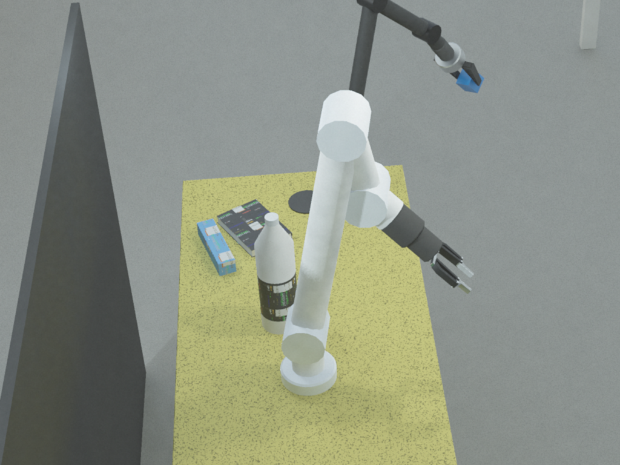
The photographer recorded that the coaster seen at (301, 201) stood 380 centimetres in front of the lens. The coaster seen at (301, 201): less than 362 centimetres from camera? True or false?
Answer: False
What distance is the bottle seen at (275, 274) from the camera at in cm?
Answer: 325
